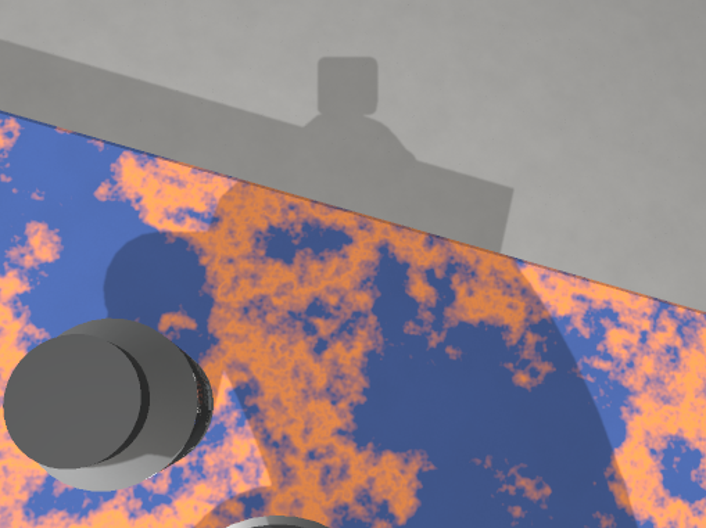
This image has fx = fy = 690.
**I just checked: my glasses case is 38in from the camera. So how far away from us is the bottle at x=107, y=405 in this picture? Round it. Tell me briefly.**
Maybe 6in.

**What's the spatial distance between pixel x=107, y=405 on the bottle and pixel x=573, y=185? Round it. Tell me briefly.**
Somewhere around 47in.

